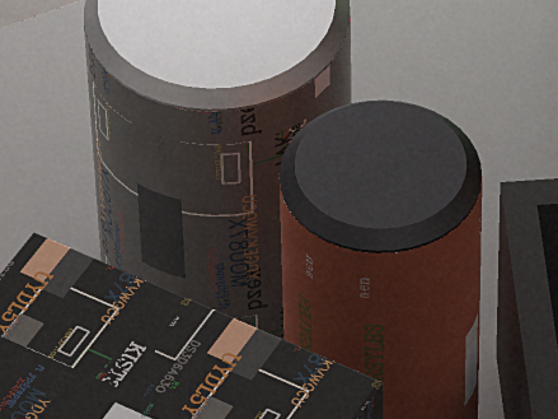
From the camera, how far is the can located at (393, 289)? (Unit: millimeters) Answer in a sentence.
I'd say 1213 mm.
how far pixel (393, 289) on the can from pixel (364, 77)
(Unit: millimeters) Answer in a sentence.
They're about 217 mm apart.
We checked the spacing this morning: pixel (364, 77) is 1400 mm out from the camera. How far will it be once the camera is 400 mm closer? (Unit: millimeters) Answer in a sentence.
Going by the figure you gave, it's 1000 mm.
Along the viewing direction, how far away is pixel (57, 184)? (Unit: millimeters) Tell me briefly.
1374 mm from the camera.
